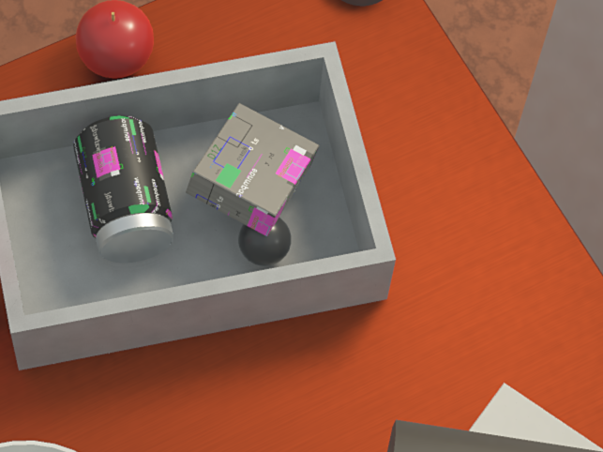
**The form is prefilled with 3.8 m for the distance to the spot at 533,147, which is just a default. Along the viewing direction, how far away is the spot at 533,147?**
Approximately 2.38 m

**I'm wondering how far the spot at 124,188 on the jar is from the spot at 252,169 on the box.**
Approximately 0.1 m

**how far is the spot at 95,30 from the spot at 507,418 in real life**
Approximately 0.47 m

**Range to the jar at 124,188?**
Approximately 1.54 m

